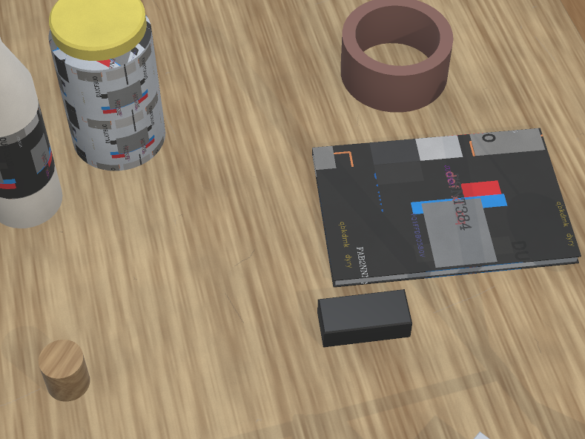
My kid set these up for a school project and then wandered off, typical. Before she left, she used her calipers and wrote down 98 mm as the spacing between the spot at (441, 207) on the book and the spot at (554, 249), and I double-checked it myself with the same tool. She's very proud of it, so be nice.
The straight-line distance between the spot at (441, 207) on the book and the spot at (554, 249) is 98 mm.
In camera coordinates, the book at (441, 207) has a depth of 948 mm.
